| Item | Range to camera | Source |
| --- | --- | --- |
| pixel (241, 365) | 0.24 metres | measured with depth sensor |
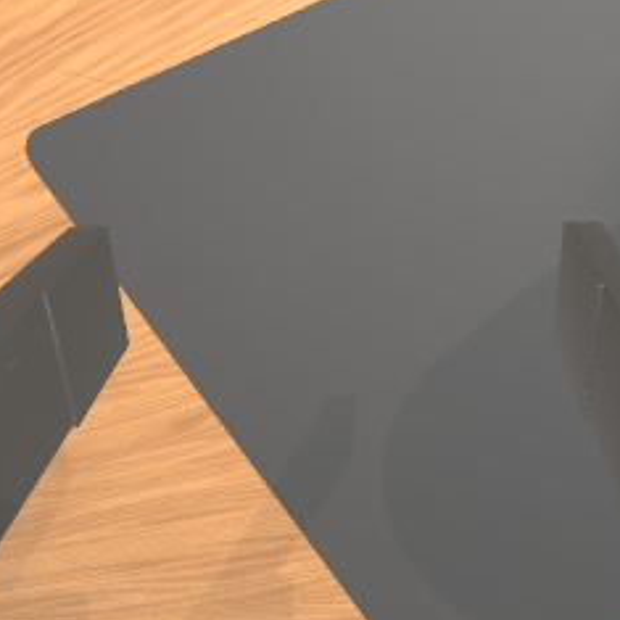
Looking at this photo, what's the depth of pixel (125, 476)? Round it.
0.31 metres
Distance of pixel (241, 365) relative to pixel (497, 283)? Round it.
0.1 metres
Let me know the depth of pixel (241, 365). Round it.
0.24 metres
